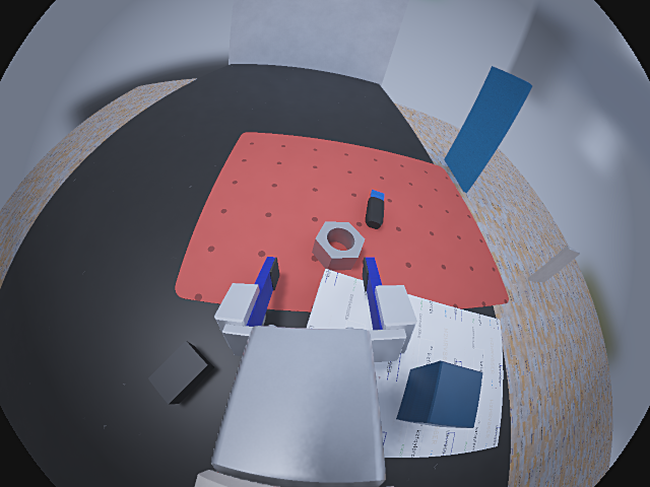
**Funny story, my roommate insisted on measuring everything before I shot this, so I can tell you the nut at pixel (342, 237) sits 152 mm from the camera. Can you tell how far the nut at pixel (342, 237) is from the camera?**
152 mm

